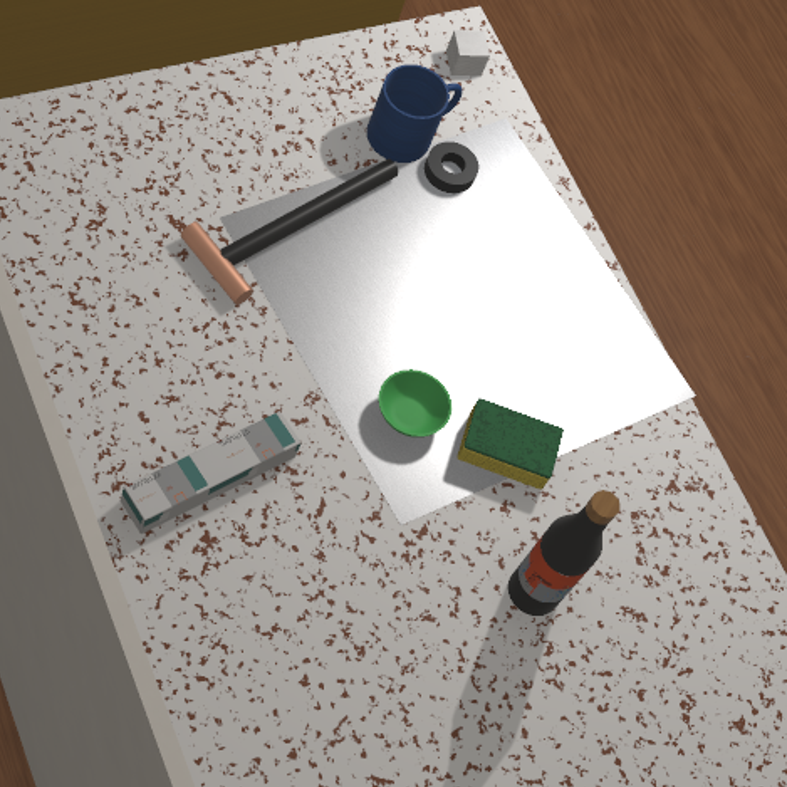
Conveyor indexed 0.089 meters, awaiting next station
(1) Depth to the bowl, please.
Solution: ~2.01 meters.
